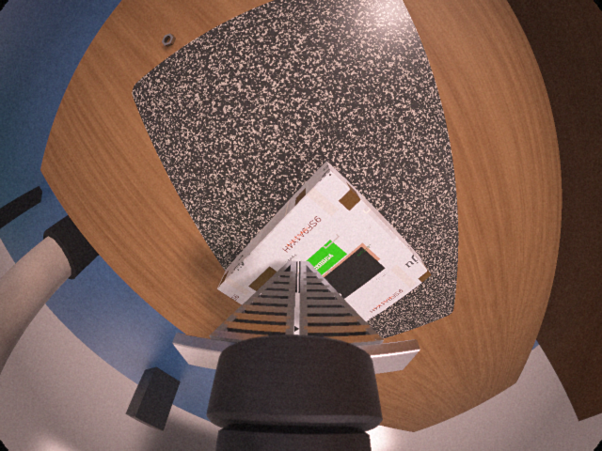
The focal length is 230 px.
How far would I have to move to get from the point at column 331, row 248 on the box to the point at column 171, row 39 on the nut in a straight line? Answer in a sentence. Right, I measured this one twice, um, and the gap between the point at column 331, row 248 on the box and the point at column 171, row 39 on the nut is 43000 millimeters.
43000 millimeters can't be right. It looks like about 204 millimeters.

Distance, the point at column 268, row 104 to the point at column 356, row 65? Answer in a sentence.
I get 69 millimeters.

